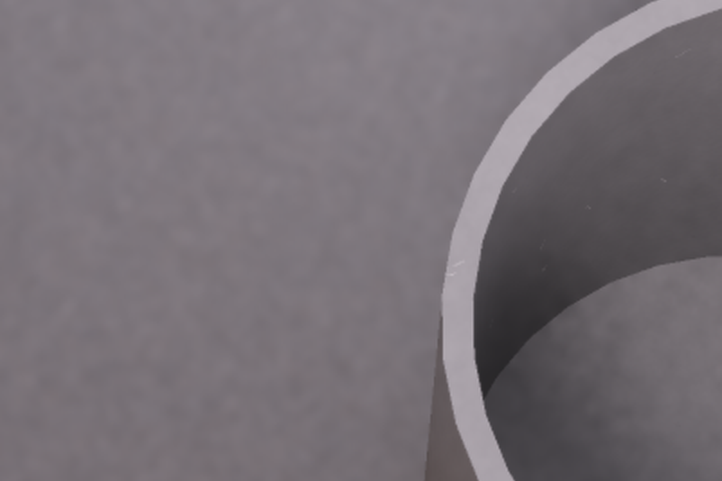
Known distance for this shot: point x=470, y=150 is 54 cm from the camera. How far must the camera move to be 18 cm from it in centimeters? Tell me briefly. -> That would be 36 cm.
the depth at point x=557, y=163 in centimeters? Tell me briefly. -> It's 47 cm away.
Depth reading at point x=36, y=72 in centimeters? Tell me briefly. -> It's 54 cm away.
